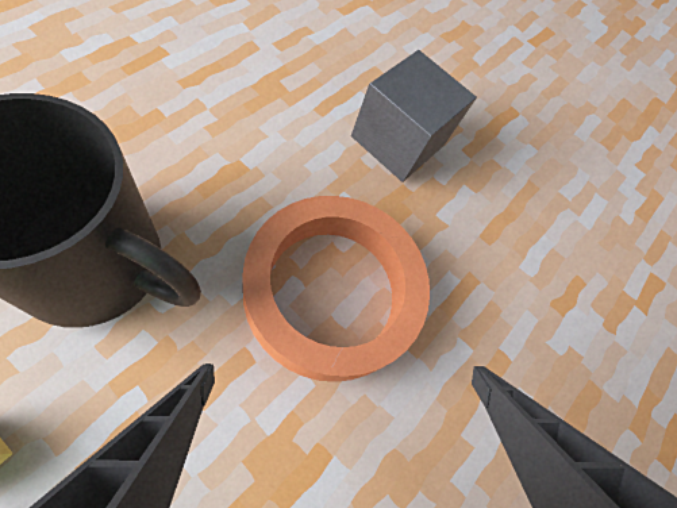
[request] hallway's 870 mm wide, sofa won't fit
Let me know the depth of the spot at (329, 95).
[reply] 312 mm
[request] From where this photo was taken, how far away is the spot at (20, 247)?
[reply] 220 mm
